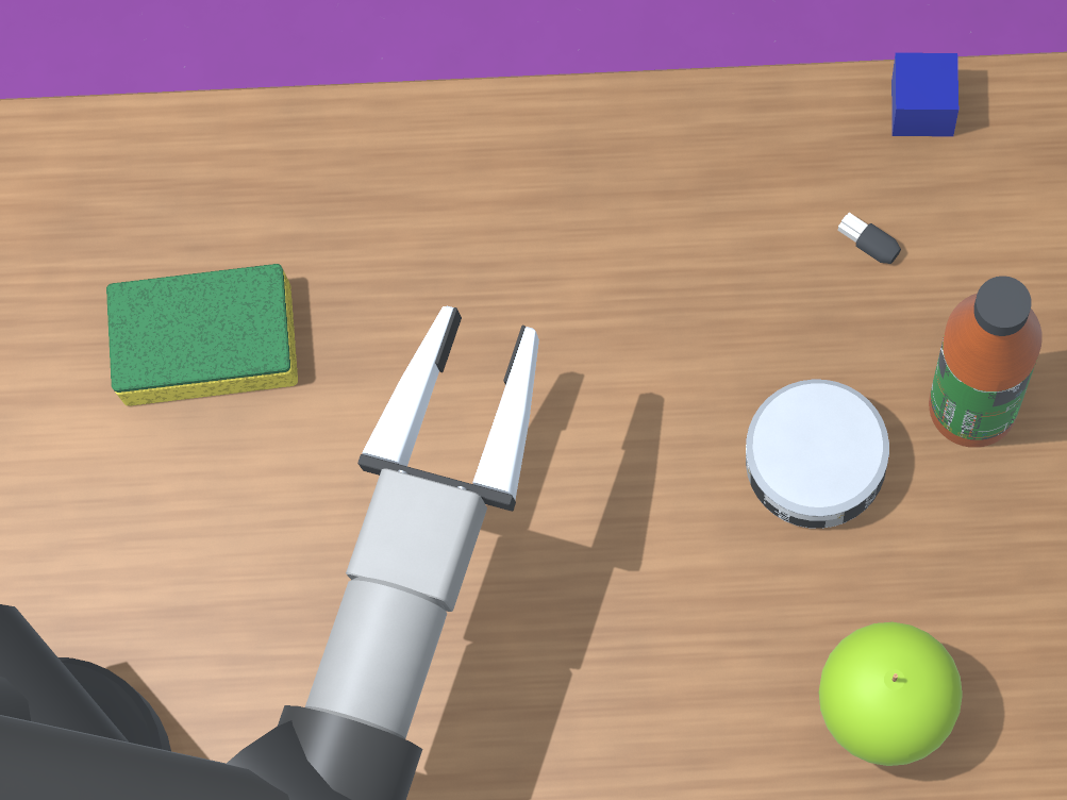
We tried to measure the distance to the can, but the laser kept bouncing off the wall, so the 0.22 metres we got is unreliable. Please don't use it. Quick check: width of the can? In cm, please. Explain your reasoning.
Distance: about 140.8 cm
Edges: (746, 454), (888, 454)
Apparent size = 888 - 746 = 142 px
Focal length: about 2390 px
True size = distance * apparent size / focal length = 140.8 * 142 / 2390 = 8.4 cm
